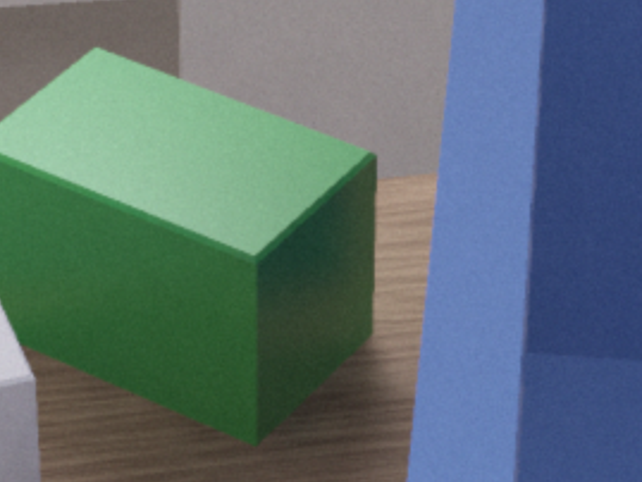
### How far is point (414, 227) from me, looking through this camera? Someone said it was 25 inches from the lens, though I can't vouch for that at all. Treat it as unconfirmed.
31.1 inches

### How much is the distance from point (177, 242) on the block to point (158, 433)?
1.9 inches

